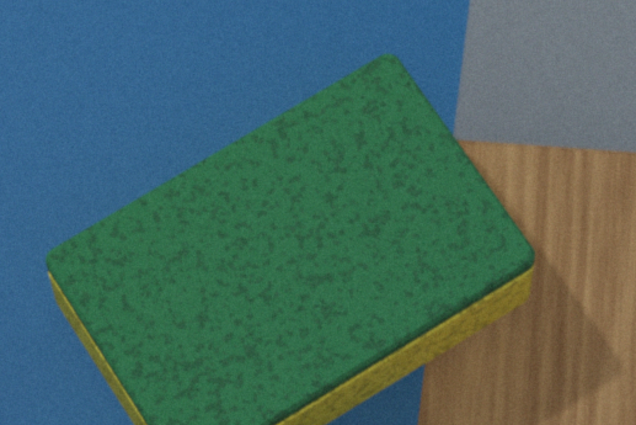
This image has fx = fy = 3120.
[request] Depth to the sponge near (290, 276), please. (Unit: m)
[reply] It's about 0.845 m away.
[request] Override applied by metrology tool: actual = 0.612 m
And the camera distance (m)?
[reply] Depth: 0.612 m.
